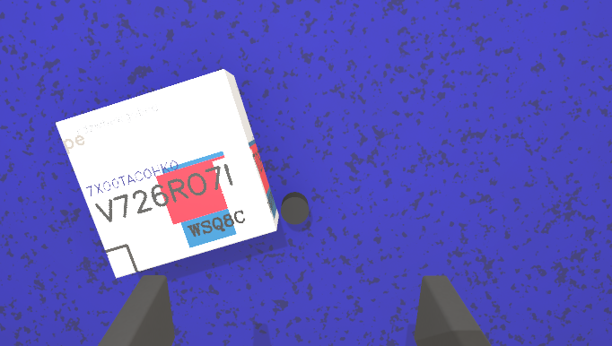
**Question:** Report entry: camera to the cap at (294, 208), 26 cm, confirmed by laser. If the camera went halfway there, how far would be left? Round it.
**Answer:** 13 cm

